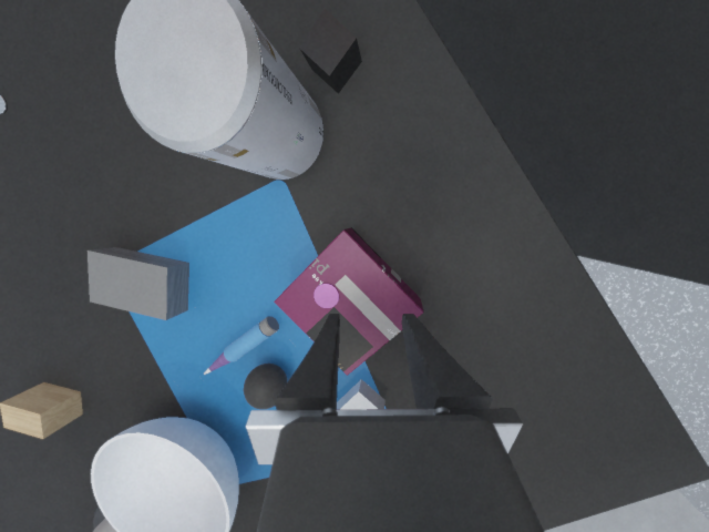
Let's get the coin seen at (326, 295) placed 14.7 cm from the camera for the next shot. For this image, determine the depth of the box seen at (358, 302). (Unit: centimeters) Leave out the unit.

20.5

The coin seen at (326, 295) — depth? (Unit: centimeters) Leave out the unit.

20.6

